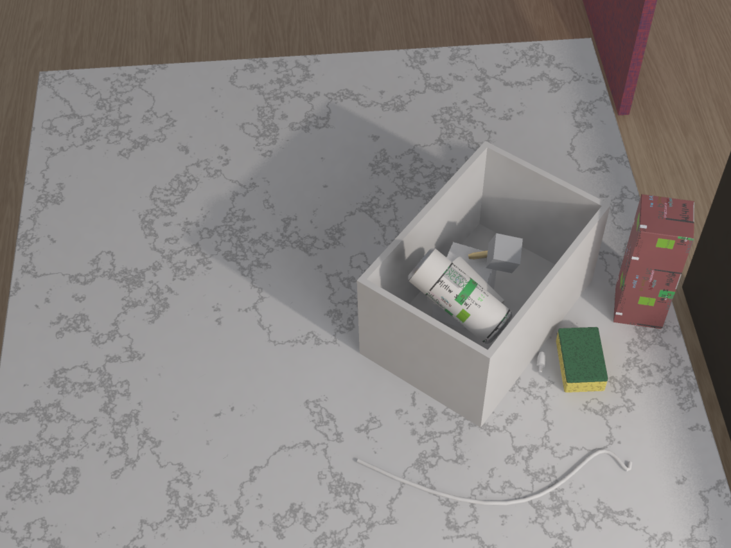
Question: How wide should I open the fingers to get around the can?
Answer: Approx. 0.05 m.

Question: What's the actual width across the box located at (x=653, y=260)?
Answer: Approx. 0.08 m.

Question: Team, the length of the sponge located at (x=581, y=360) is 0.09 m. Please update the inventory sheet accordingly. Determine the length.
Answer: 0.09 m.

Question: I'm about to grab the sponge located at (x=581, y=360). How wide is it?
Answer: Approx. 0.06 m.

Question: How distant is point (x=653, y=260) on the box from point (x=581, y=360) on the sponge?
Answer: Approx. 0.16 m.

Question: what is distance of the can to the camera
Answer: Approx. 1.34 m.

